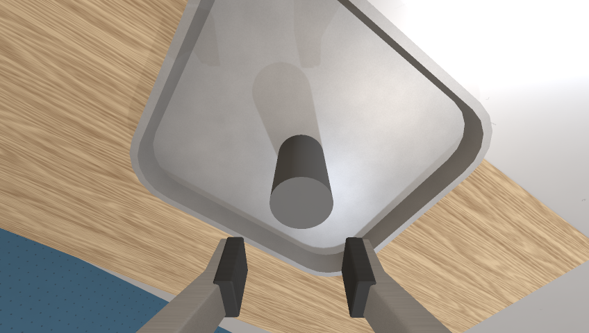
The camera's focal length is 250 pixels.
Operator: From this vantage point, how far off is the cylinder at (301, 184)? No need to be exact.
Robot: Approx. 14 cm.
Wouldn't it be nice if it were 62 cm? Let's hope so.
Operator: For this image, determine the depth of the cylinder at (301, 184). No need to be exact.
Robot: Approx. 14 cm.
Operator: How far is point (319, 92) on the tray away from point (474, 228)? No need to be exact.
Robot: Approx. 20 cm.
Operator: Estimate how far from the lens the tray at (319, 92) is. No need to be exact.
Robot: Approx. 18 cm.
